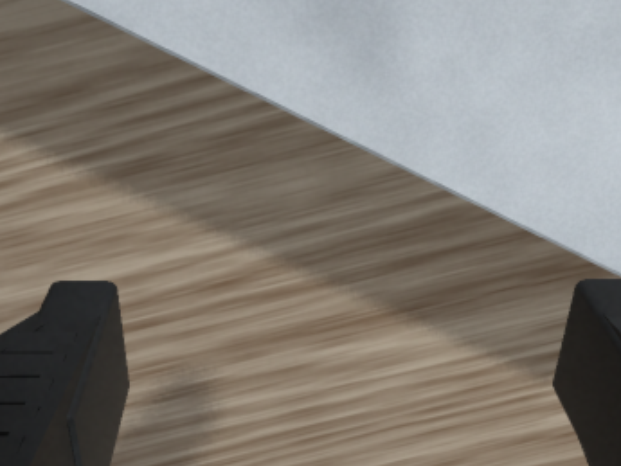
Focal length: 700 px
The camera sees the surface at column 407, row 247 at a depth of 19.8cm.
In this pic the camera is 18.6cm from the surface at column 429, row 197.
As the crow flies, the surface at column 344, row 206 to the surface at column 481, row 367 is 6.4cm.
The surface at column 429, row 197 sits 18.6cm from the camera.
